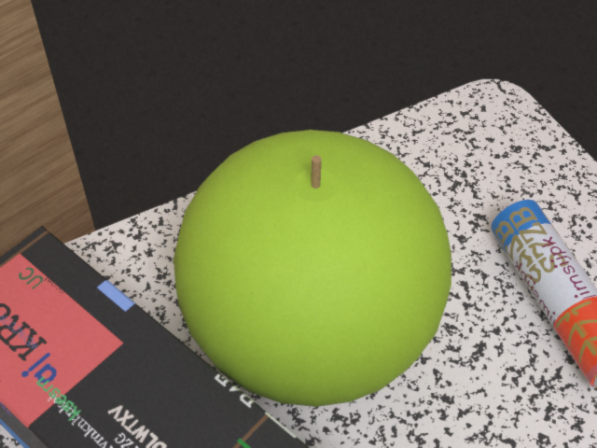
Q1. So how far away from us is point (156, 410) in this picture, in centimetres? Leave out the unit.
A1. 23.8

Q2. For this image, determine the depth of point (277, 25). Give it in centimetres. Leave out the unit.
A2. 142.1

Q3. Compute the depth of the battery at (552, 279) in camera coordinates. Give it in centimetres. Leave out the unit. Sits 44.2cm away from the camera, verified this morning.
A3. 44.2

